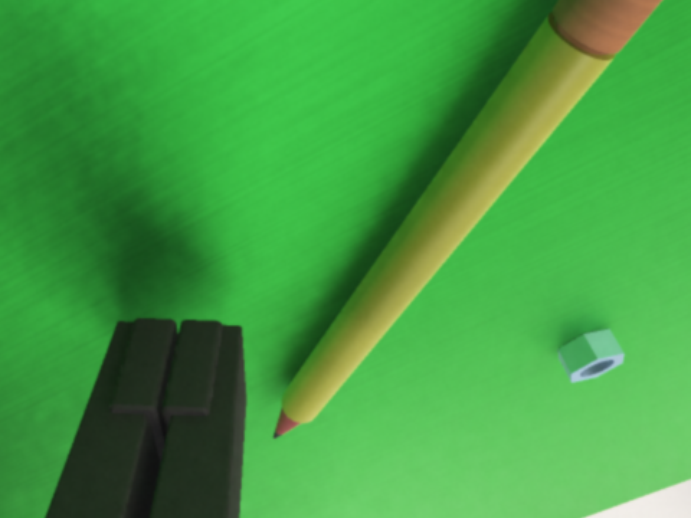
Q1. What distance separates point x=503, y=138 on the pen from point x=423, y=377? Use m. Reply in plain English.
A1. Approximately 0.109 m.

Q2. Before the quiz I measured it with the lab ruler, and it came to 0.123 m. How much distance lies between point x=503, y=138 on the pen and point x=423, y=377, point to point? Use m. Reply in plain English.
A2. It comes to 0.123 m.

